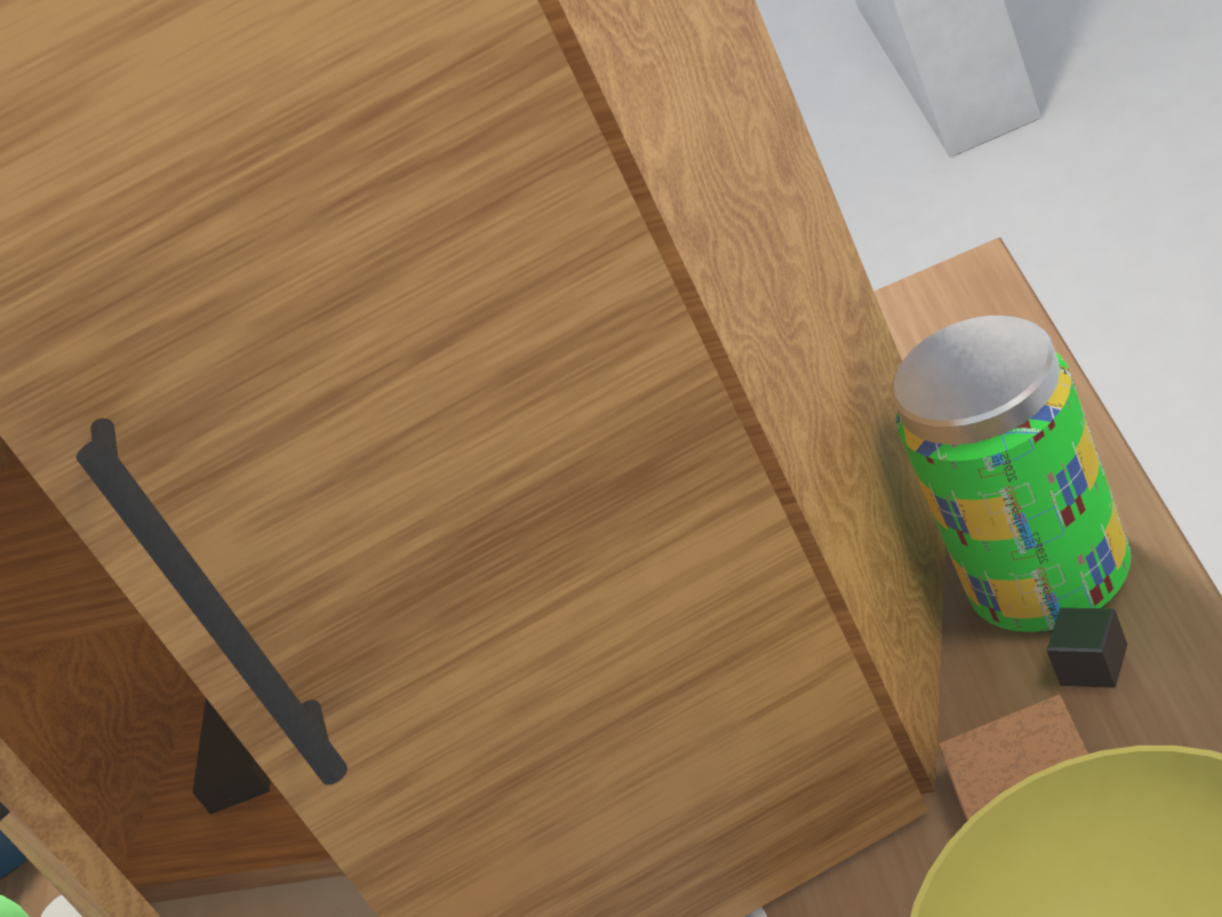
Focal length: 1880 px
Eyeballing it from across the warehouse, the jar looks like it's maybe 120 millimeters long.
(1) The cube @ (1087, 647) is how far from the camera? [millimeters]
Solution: 869 millimeters, roughly.
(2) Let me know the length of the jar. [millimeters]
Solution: 147 millimeters end to end.
